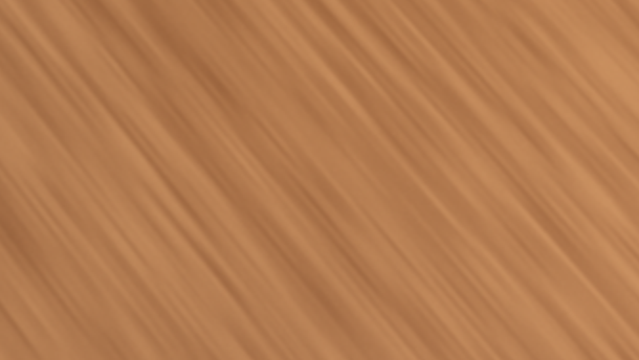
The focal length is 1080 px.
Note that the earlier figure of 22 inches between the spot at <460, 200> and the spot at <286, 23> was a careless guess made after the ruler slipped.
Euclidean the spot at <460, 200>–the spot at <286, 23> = 2.8 inches
